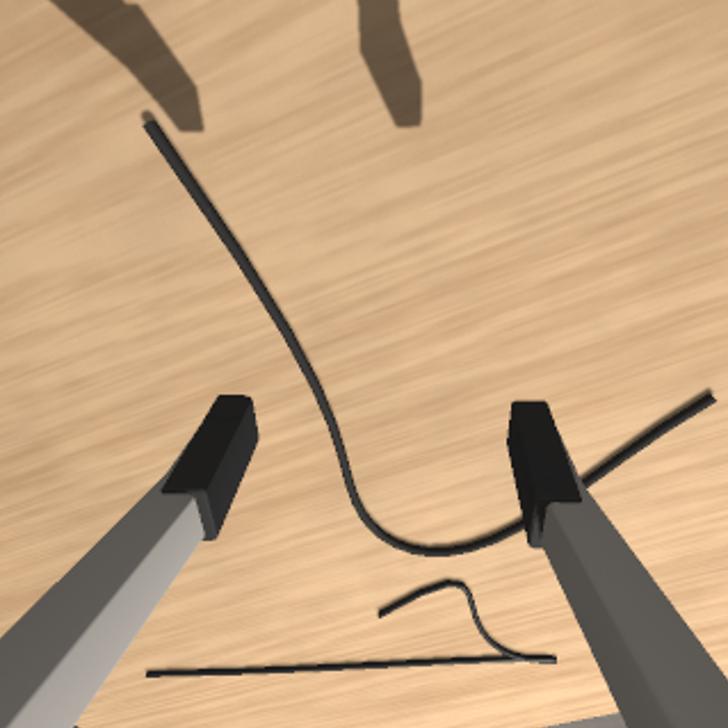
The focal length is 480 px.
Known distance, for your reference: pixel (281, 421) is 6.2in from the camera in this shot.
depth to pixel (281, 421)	6.2in.
